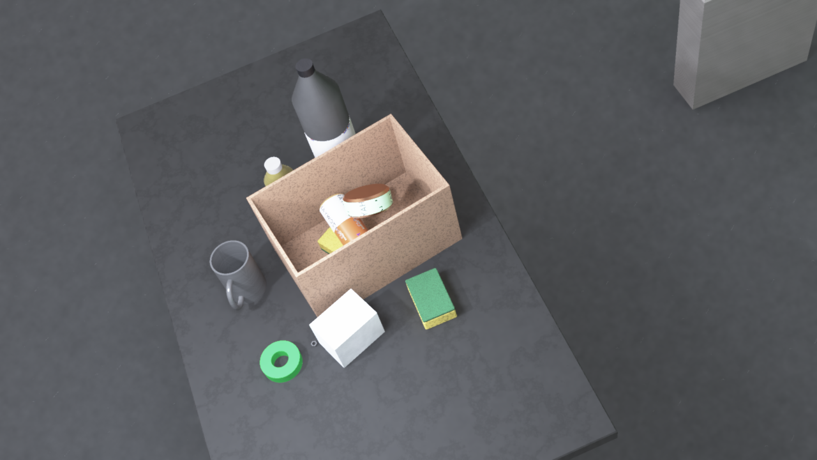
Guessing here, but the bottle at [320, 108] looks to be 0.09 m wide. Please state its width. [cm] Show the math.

Depth ≈ 169.2 cm
Endpoints: (296, 113), (341, 94)
Span in the image = sqrt((341 - 296)^2 + (113 - 94)^2) = 49 px
Focal length ≈ 960 px
Real span = depth * span in the image / focal length = 169.2 * 49 / 960 = 8.6 cm
